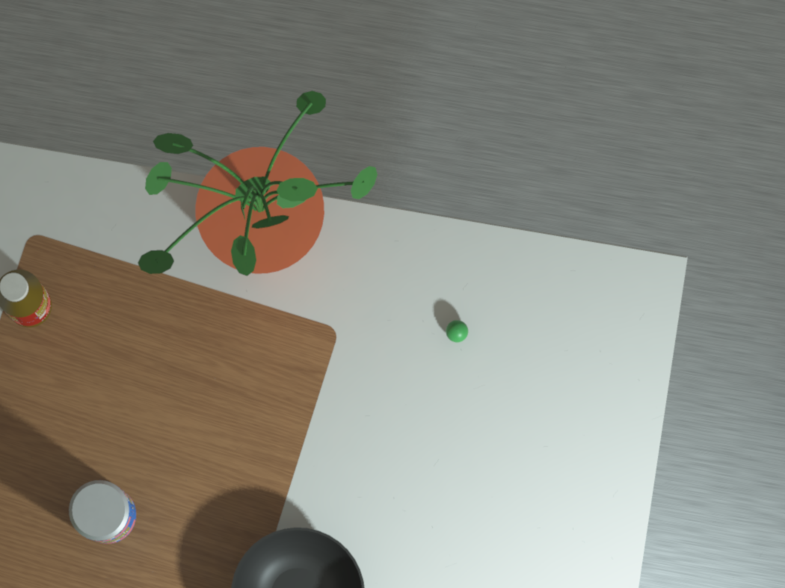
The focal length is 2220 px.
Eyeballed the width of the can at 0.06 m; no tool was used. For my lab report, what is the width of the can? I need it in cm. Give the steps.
Distance ≈ 244.7 cm
Opposite edges: (72, 497), (132, 527)
Size in pixels = √((132 - 72)² + (527 - 497)²) = 67 px
Physical size = distance × size in pixels / focal length = 244.7 × 67 / 2220 = 7.4 cm
